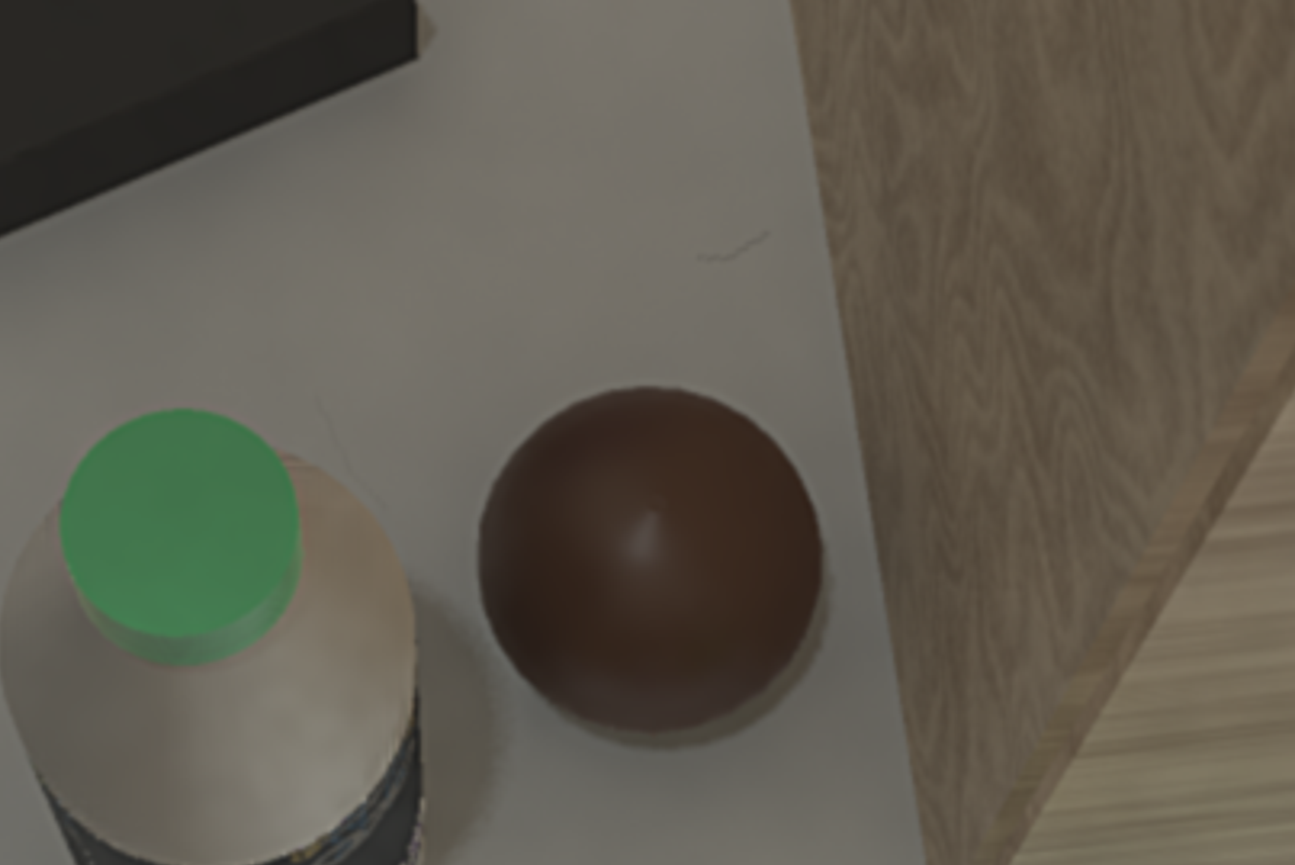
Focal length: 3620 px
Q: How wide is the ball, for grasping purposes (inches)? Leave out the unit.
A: 2.2
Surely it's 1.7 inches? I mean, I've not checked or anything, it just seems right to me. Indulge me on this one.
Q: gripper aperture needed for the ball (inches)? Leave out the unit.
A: 2.2
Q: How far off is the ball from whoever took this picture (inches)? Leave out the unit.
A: 22.2
